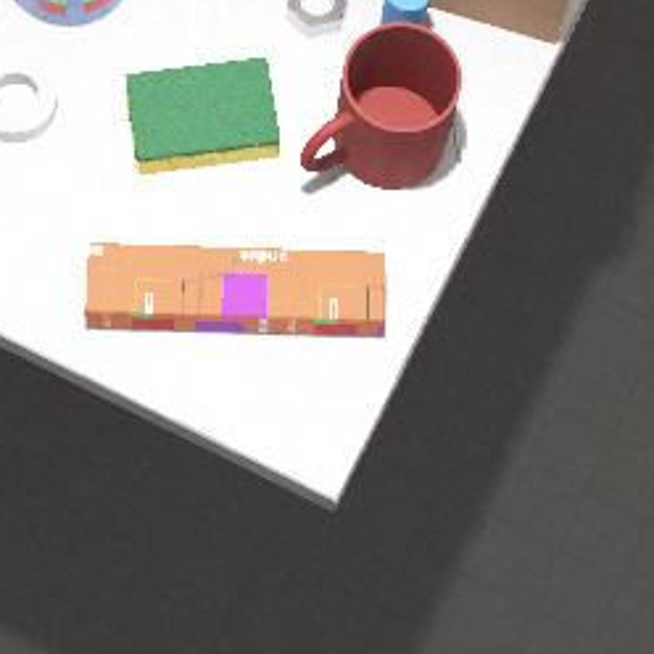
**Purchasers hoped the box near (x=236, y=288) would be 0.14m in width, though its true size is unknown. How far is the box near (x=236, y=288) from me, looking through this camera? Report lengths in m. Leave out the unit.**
1.56

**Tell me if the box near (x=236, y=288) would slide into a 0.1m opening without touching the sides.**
yes

